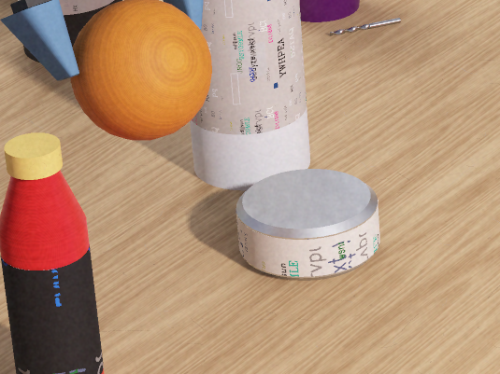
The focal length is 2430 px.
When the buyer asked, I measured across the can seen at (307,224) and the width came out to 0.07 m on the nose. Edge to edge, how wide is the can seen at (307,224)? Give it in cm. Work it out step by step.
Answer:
Actual span = 7.0 cm (as stated)
There's nothing to calculate: the width is 7.0 cm.
